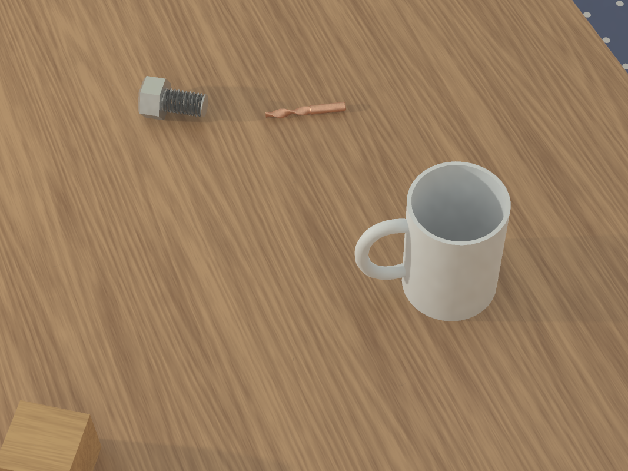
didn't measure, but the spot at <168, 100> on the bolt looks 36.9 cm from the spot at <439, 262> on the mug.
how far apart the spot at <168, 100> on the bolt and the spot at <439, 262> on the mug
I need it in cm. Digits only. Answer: 28.7
